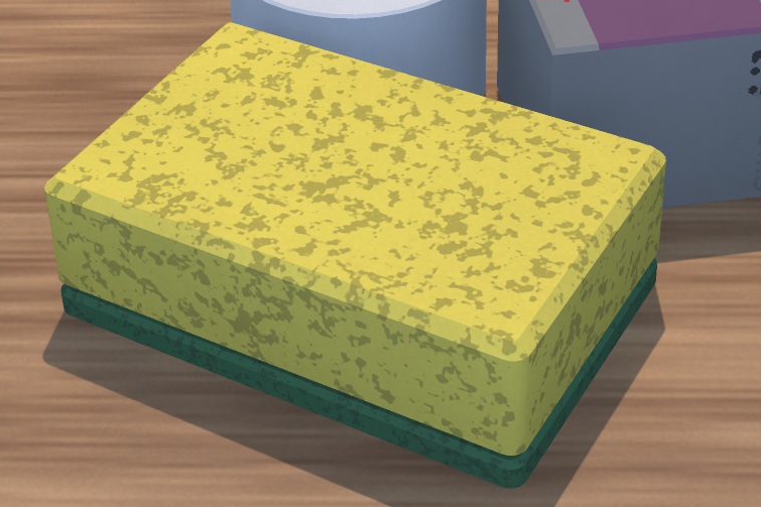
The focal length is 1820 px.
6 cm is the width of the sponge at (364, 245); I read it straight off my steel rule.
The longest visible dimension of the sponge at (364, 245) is 9 cm.
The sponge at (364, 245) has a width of 6 cm.
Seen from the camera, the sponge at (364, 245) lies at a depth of 27 cm.
